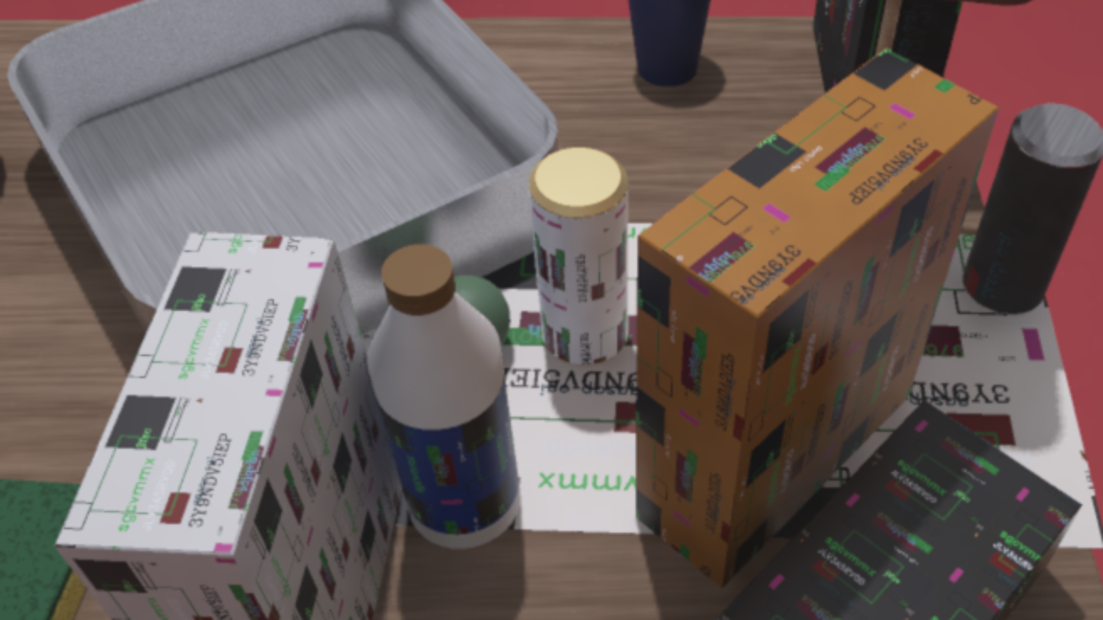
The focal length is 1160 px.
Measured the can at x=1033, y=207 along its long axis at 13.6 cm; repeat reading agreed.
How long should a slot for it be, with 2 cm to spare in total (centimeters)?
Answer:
15.6 cm
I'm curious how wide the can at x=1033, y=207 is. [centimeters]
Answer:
~5.1 cm
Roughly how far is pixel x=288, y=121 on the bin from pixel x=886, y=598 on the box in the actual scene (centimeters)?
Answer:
~54.9 cm
